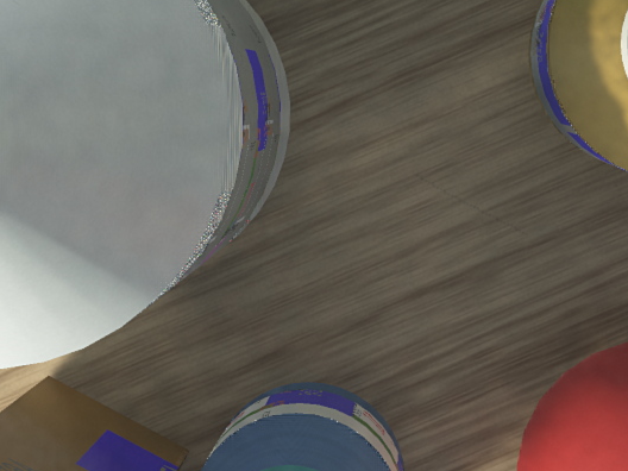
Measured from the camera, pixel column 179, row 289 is 58.7 centimetres away.
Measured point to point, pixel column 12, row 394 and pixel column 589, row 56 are 18.7 centimetres apart.
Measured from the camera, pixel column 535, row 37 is 54.4 centimetres away.
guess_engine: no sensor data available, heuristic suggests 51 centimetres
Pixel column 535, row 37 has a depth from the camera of 54.4 centimetres.
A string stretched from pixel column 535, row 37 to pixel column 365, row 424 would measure 9 centimetres.
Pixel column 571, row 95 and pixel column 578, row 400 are 9.2 centimetres apart.
